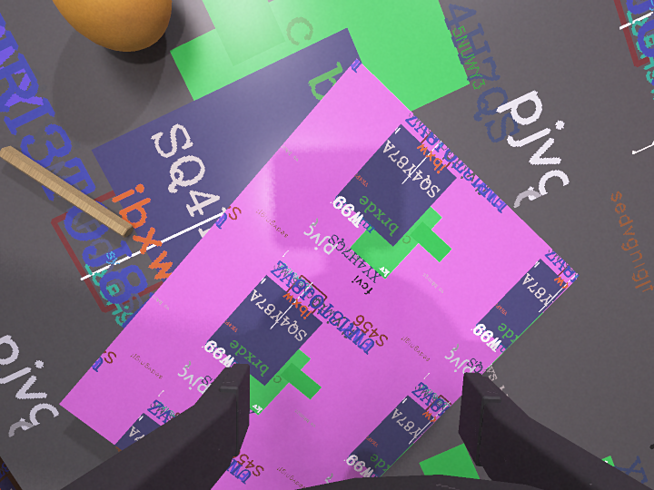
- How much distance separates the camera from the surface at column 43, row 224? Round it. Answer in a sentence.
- The depth at the surface at column 43, row 224 is 17 centimetres.
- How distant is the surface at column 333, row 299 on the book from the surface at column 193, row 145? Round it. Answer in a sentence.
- Measured point to point, the surface at column 333, row 299 on the book and the surface at column 193, row 145 are 10 centimetres apart.
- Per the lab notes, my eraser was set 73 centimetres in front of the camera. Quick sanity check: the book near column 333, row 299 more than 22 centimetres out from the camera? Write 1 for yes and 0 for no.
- 0
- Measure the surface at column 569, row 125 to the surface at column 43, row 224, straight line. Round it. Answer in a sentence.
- The distance from the surface at column 569, row 125 to the surface at column 43, row 224 is 26 centimetres.
